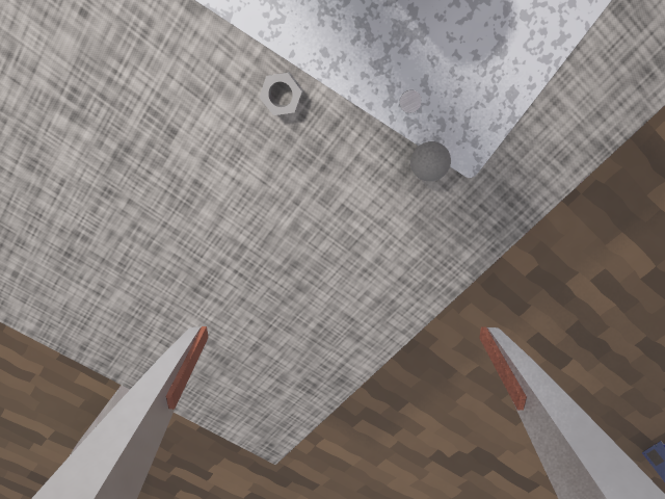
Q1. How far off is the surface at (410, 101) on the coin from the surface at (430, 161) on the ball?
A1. 0.071 meters

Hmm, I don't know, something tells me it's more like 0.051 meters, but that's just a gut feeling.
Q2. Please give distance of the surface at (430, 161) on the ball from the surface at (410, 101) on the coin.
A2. 0.071 meters

